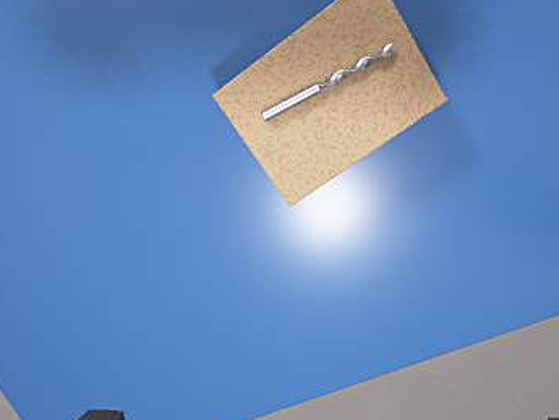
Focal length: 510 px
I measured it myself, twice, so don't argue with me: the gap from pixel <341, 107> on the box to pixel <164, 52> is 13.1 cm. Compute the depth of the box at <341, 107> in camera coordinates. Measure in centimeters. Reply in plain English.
The distance from the camera to the box at <341, 107> is 33.1 cm.
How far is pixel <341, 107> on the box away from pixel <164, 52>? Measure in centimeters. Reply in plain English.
A straight line from pixel <341, 107> on the box to pixel <164, 52> would be 13.1 cm long.
